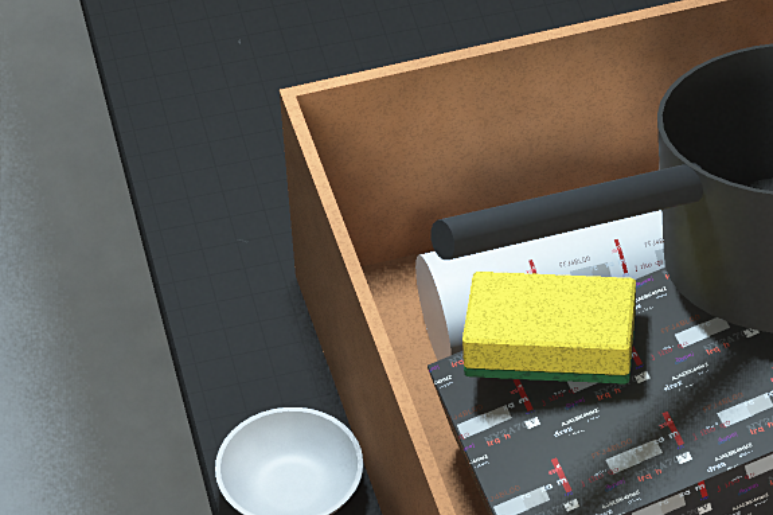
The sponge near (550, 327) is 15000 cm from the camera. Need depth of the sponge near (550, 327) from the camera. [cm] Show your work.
15000 cm can't be right, so I'll go by the picture.
Physical size ≈ 9.6 cm
Edge pixels: (466, 323), (634, 331)
Size in pixels = sqrt((634 - 466)^2 + (331 - 323)^2) = 168 px
Focal length ≈ 2870 px
Distance from the camera = focal length * physical size / size in pixels = 2870 * 9.6 / 168 = 164.0 cm
